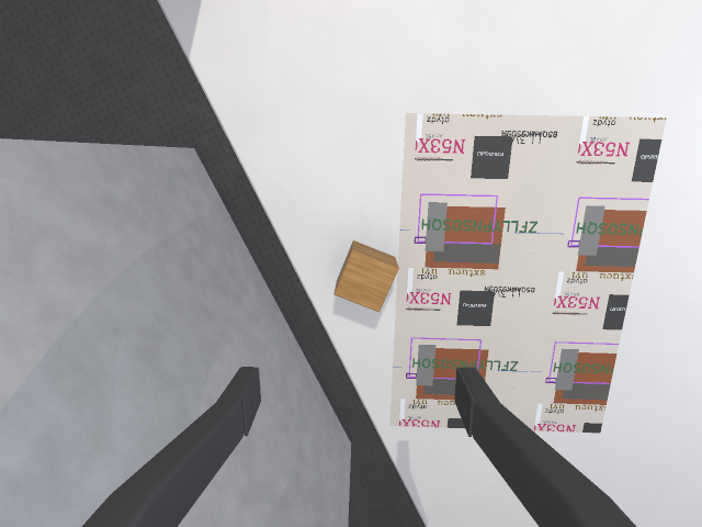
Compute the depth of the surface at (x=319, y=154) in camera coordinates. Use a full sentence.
Along the camera's viewing axis, the surface at (x=319, y=154) is 33.9 cm out.

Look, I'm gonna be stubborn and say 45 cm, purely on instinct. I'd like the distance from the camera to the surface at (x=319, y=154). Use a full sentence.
Relative to the camera, the surface at (x=319, y=154) sits at a depth of 33.9 cm.

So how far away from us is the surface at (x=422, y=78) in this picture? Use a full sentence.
The depth of the surface at (x=422, y=78) is 32.2 cm.

